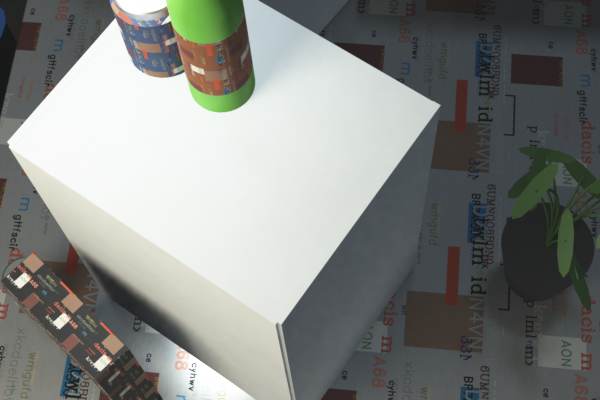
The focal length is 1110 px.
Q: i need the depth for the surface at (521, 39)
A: Its depth is about 189 cm.
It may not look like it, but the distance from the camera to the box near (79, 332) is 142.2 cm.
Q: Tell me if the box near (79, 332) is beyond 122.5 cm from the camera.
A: yes
